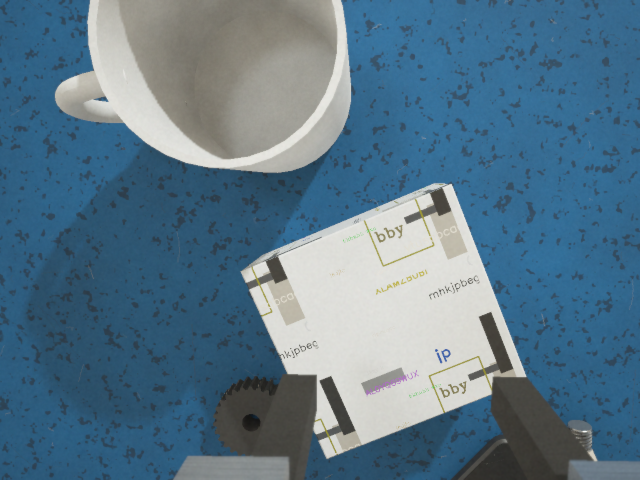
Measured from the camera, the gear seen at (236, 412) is 27.7 cm away.
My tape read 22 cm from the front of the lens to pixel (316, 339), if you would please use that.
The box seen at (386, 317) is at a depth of 21.6 cm.
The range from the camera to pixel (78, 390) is 29 cm.
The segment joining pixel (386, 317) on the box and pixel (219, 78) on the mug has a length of 15.7 cm.
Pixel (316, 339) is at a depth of 22 cm.
